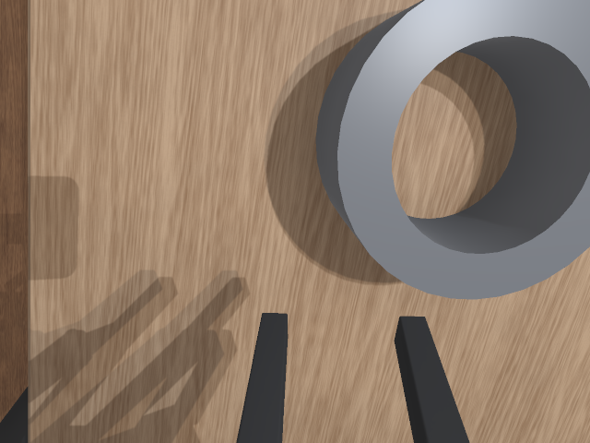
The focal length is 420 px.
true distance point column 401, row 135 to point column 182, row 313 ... 13.4 centimeters
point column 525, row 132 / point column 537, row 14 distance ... 6.6 centimeters
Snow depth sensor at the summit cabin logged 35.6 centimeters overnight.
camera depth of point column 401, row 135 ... 19.3 centimeters
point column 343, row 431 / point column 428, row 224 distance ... 12.8 centimeters
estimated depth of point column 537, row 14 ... 13.7 centimeters
